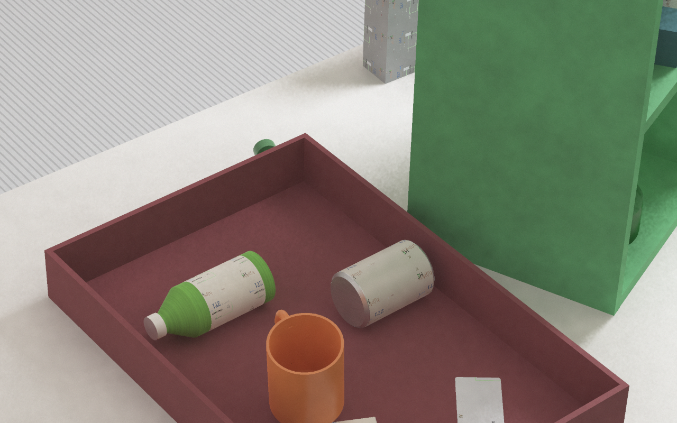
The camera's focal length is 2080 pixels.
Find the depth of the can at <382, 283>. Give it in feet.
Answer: Maybe 8.2 feet.
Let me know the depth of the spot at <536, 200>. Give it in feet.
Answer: Roughly 8.3 feet.
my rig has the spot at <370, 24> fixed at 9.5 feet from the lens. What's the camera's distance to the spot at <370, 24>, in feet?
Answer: According to the information above, 9.5 feet.
